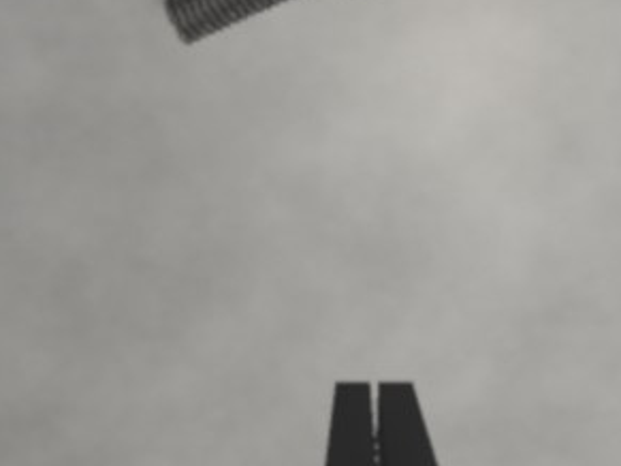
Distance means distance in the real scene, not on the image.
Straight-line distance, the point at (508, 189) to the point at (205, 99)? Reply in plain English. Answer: The straight-line distance between the point at (508, 189) and the point at (205, 99) is 12.2cm.
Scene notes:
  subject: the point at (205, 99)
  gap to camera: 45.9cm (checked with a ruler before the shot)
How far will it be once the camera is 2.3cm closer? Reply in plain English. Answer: Going by the figure you gave, it's 43.6cm.
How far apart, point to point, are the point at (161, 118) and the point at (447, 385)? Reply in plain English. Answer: Taking depth into account, the point at (161, 118) and the point at (447, 385) are 17.5cm apart.
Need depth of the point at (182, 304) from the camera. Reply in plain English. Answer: The point at (182, 304) is at a depth of 49.9cm.
